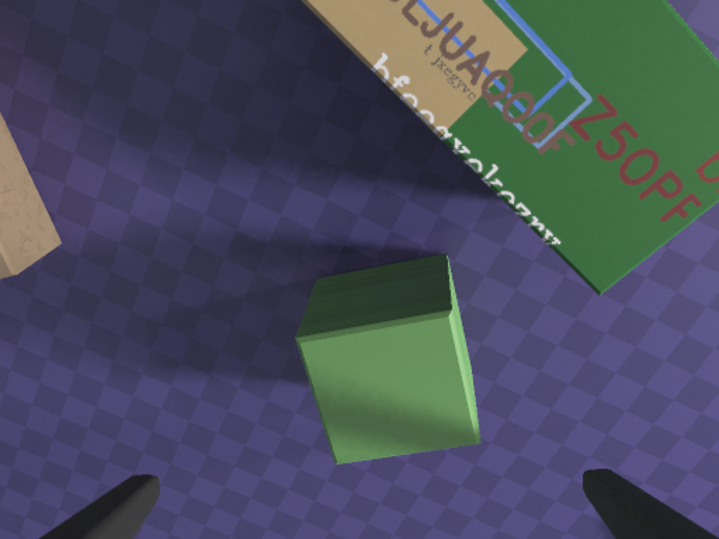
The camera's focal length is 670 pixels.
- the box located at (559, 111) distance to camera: 11 cm
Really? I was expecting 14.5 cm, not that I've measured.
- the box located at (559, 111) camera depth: 11 cm
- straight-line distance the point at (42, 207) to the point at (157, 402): 6.8 cm
